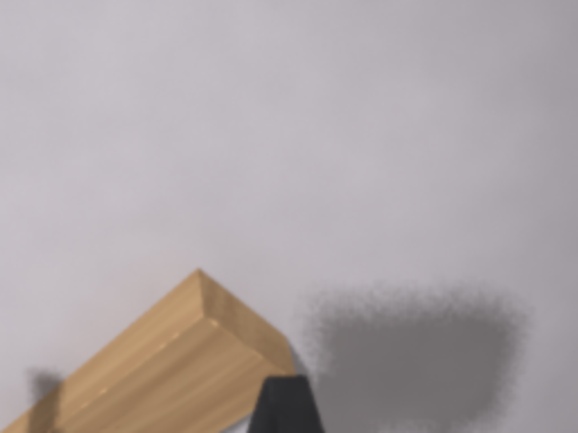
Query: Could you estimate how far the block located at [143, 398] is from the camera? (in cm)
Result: 12.2cm
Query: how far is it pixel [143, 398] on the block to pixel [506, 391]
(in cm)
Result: 14.2cm
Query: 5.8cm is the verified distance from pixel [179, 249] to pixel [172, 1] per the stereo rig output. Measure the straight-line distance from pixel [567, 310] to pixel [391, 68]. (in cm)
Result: 11.4cm
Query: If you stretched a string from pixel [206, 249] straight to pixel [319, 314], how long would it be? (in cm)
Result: 3.9cm
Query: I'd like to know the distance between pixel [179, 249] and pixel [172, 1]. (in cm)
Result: 5.8cm
